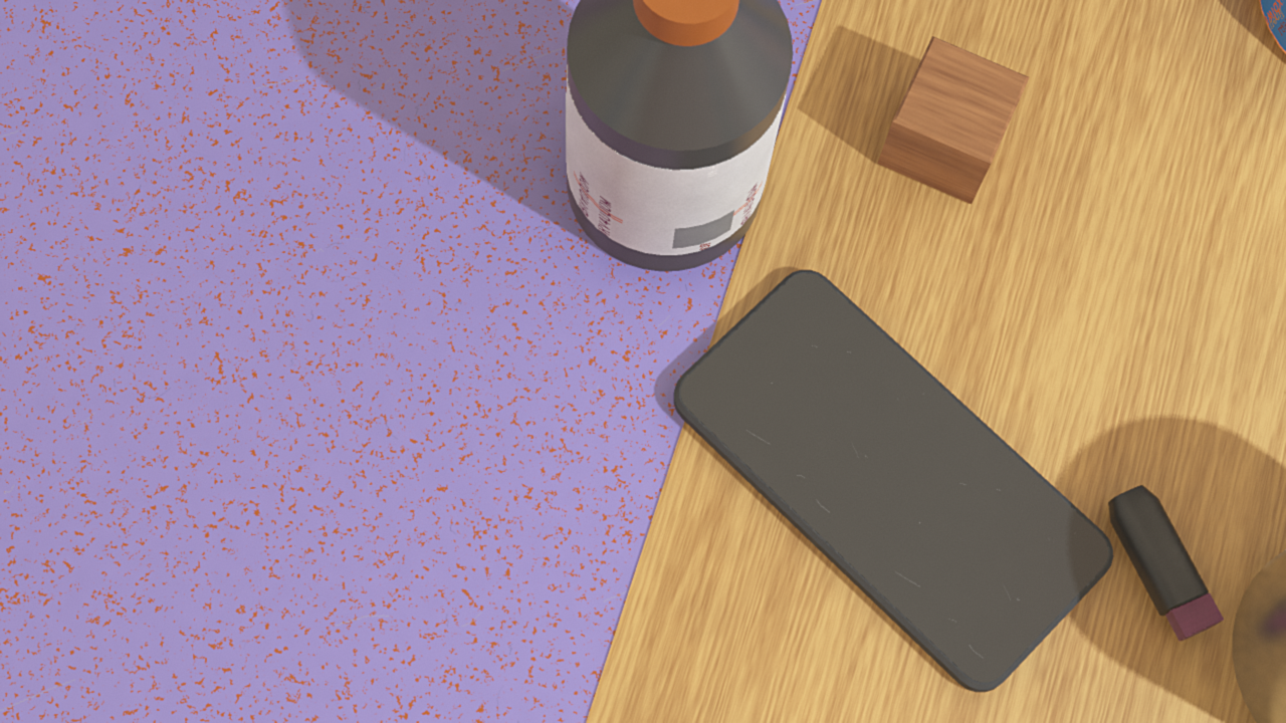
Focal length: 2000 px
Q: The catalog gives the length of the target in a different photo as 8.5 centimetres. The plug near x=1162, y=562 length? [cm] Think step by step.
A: Distance from the camera: about 63.4 cm
Edge pixels: (1124, 492), (1200, 632)
Apparent span = sqrt((1200 - 1124)^2 + (632 - 492)^2) = 159 px
Physical span = distance from the camera * apparent span / focal length = 63.4 * 159 / 2000 = 5.0 cm
